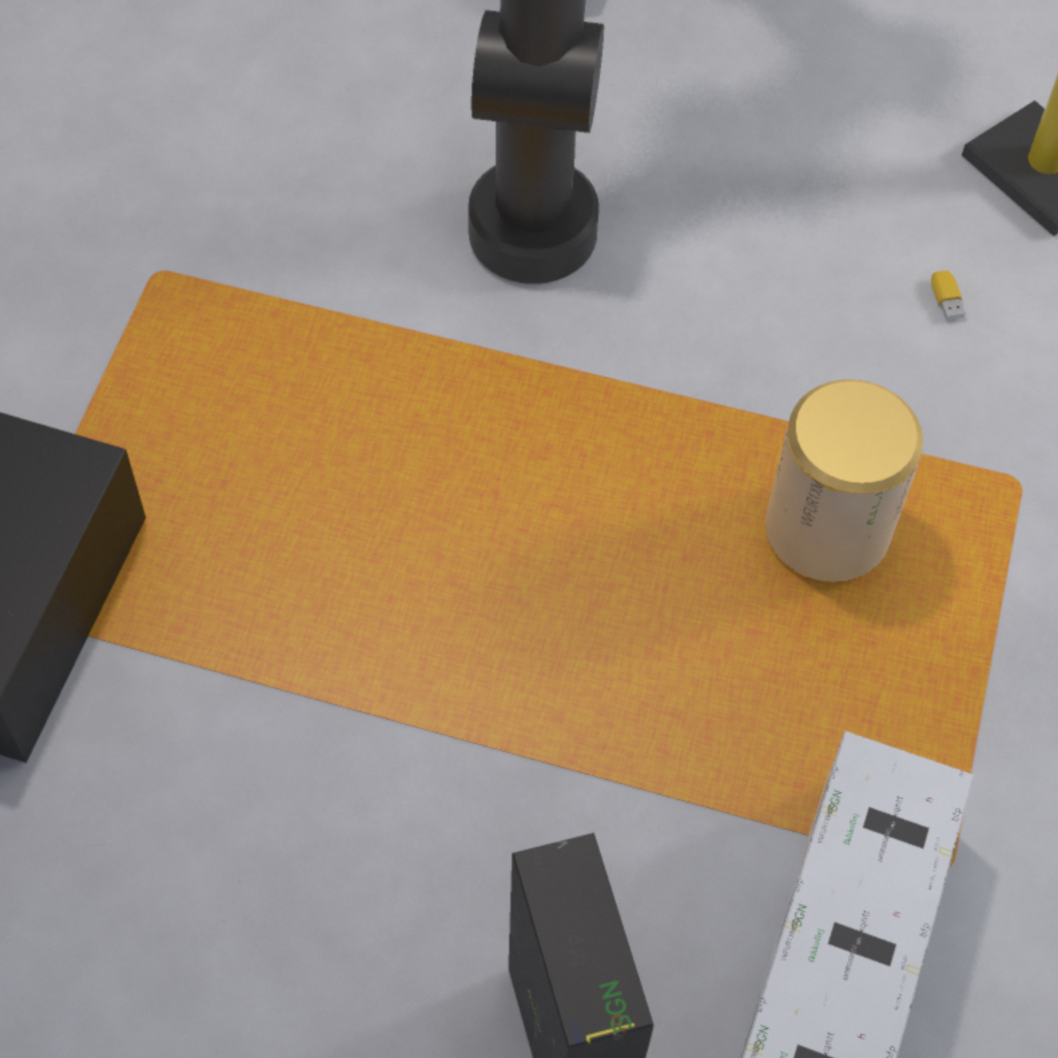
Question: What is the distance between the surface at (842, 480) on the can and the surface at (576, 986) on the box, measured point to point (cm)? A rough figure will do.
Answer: 34 cm

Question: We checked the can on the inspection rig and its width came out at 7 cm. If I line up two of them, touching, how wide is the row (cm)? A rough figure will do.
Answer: 14 cm

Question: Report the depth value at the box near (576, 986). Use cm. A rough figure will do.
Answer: 85 cm

